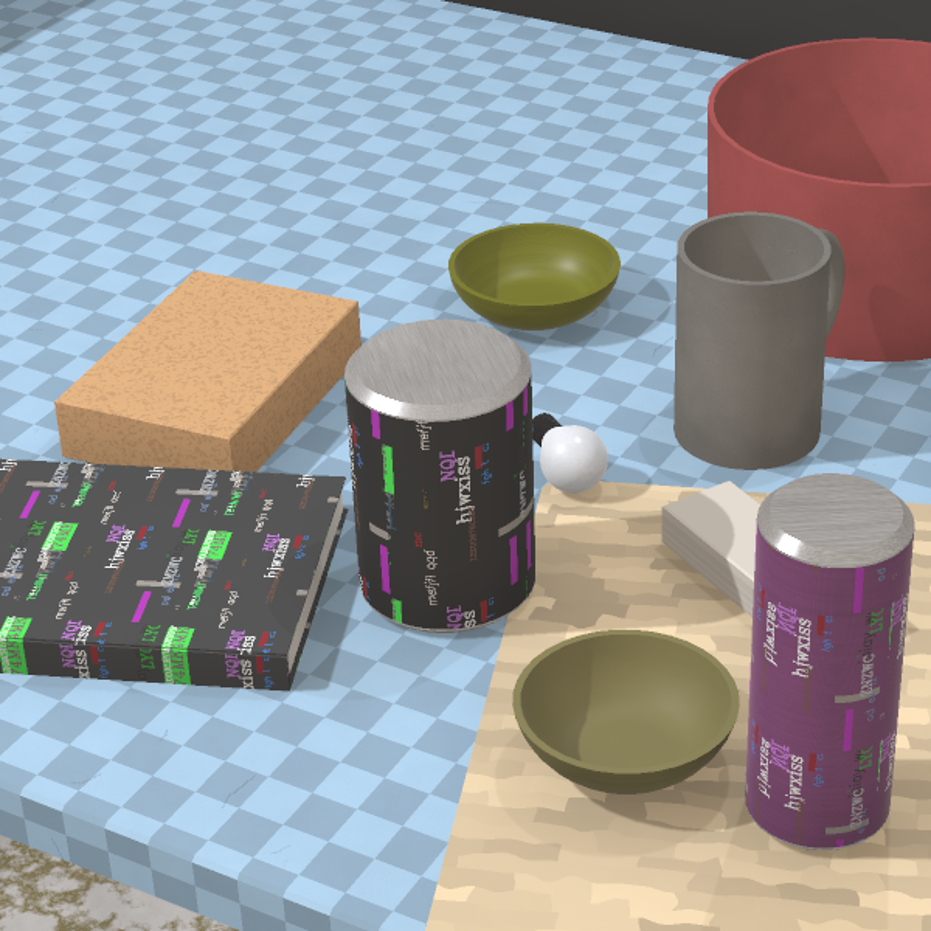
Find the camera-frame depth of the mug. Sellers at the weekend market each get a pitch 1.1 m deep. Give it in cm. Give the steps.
Actual size ≈ 6.6 cm
Edges: (675, 339), (824, 342)
Size in pixels = sqrt((824 - 675)^2 + (342 - 339)^2) = 149 px
Focal length ≈ 2360 px
Depth = focal length * actual size / size in pixels = 2360 * 6.6 / 149 = 104.5 cm
